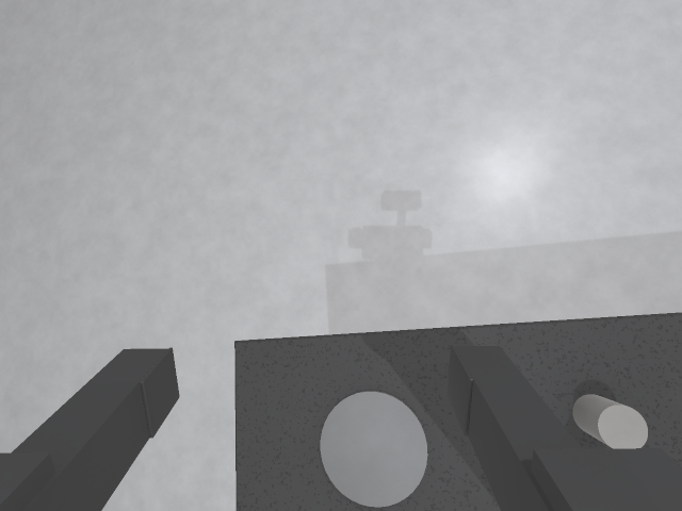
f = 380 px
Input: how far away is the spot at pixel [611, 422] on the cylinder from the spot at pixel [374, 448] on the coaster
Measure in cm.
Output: 16.4 cm
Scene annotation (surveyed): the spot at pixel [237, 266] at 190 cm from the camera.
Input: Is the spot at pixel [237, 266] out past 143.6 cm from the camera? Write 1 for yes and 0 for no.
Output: 1
